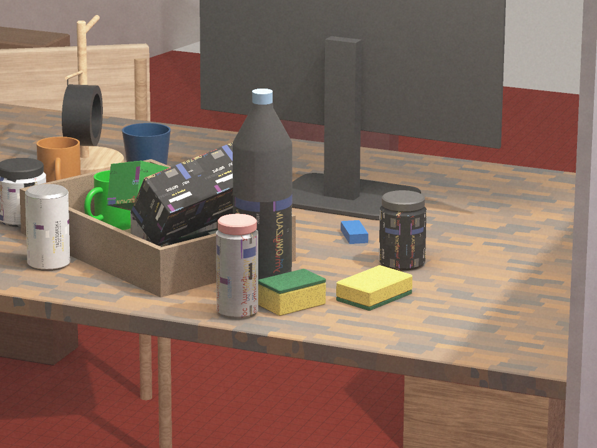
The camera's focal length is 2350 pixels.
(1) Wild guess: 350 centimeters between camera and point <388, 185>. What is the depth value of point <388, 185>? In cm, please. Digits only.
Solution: 400
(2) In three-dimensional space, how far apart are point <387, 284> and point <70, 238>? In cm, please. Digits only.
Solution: 53
